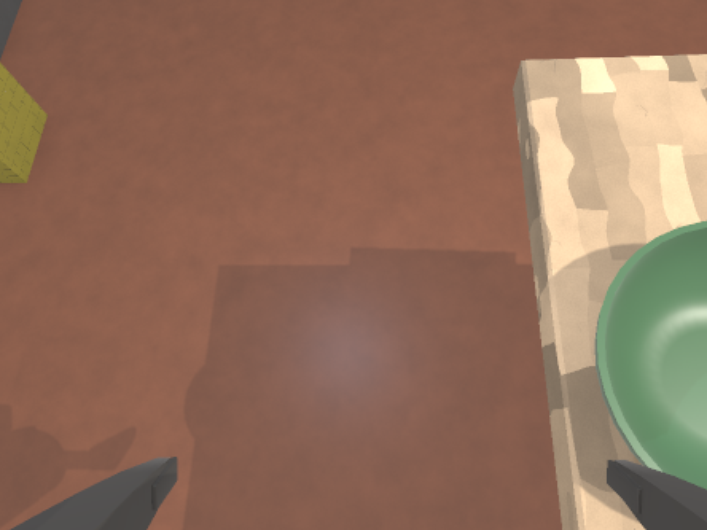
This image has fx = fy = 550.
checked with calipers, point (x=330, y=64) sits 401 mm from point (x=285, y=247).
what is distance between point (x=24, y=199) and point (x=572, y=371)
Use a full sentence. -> The Euclidean distance from point (x=24, y=199) to point (x=572, y=371) measures 1064 mm.
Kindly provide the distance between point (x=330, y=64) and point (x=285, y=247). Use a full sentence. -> The vector from point (x=330, y=64) to point (x=285, y=247) has a length of 401 mm.
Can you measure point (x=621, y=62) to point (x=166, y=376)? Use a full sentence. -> The Euclidean distance from point (x=621, y=62) to point (x=166, y=376) measures 775 mm.
